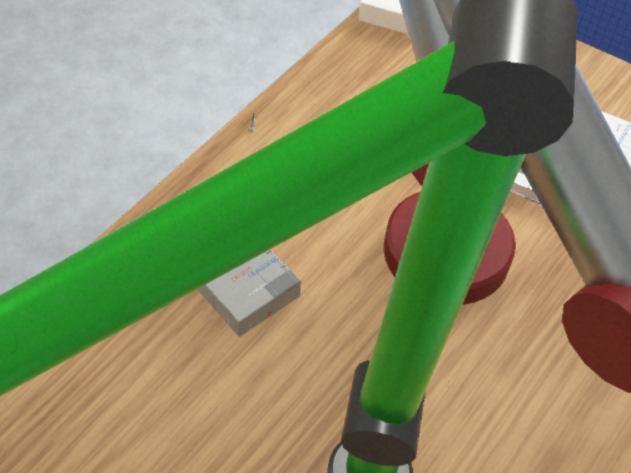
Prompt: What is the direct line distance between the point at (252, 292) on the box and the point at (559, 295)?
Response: ~30.4 cm.

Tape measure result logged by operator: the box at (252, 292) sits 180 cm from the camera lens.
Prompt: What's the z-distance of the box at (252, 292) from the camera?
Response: 180 cm.

